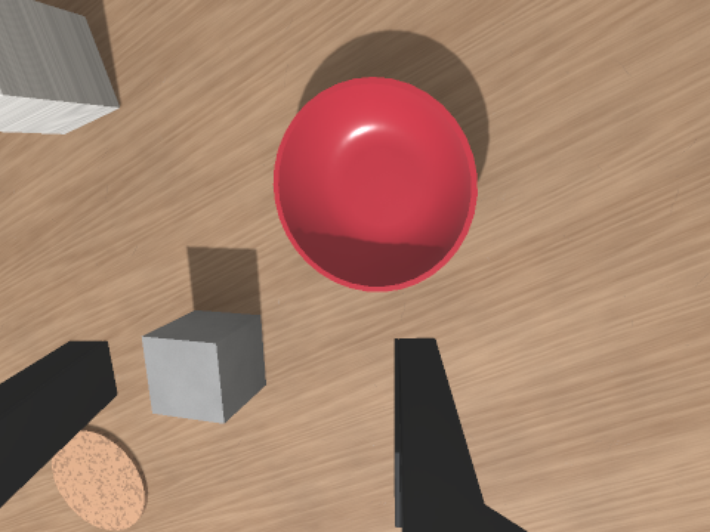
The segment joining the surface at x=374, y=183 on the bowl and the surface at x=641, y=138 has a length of 0.134 m.
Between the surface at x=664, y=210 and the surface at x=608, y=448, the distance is 0.134 m.
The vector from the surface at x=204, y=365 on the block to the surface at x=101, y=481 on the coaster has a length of 0.197 m.
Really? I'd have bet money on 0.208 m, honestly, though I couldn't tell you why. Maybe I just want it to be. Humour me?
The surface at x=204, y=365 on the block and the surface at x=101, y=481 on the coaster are 0.197 m apart.
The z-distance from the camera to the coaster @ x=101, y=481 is 0.39 m.
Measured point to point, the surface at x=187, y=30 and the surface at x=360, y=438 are 0.268 m apart.
